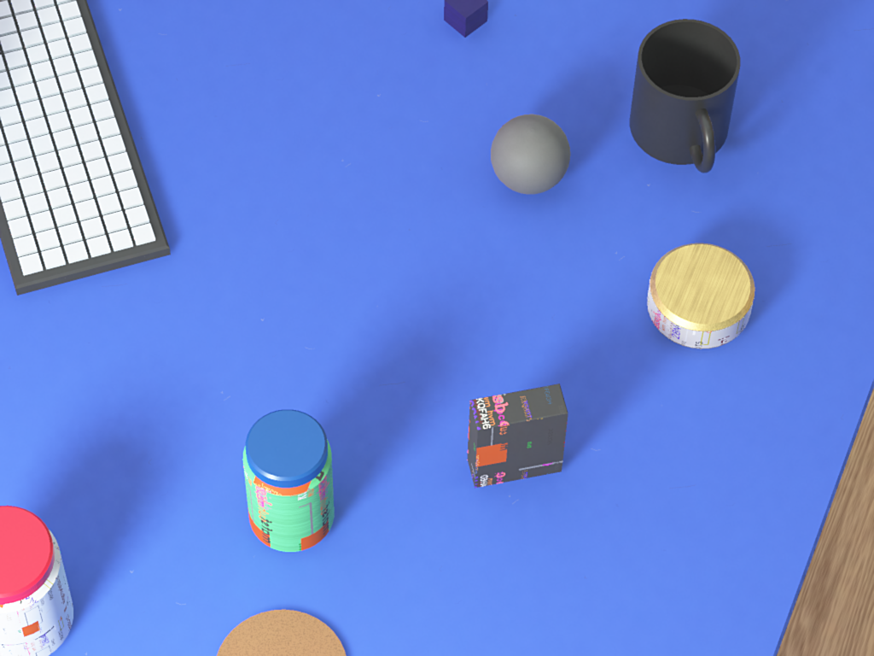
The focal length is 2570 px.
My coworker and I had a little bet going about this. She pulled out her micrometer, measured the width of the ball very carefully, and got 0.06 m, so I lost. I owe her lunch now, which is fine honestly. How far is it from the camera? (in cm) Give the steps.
Actual size = 6.0 cm (from the question)
Edge pixels: (491, 154), (569, 154)
Apparent size = 569 - 491 = 78 px
Distance from the camera = focal length · actual size / apparent size = 2570 · 6.0 / 78 = 197.7 cm
